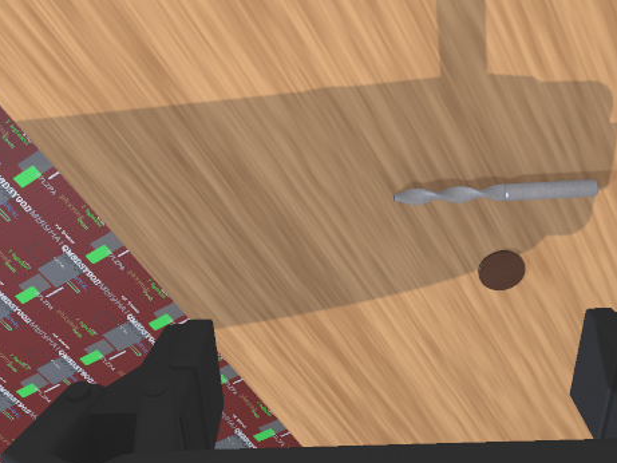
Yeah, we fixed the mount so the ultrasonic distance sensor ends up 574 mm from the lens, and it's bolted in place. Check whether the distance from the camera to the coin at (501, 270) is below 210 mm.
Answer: No
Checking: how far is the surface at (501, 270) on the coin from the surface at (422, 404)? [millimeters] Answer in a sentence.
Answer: Between the surface at (501, 270) on the coin and the surface at (422, 404), the distance is 107 mm.
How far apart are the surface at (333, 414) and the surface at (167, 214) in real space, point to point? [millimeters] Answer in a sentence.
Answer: The straight-line distance between the surface at (333, 414) and the surface at (167, 214) is 166 mm.
